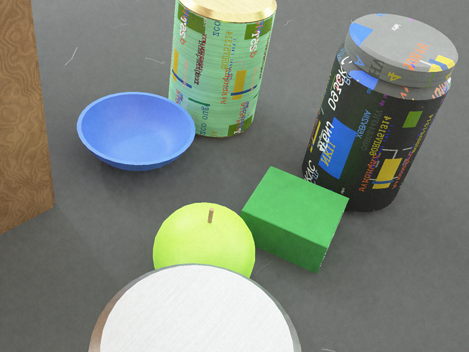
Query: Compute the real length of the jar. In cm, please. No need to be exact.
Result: 13 centimeters
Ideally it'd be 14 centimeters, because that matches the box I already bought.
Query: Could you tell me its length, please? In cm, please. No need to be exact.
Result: 13 centimeters
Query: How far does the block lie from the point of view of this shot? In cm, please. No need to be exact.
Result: 35 centimeters
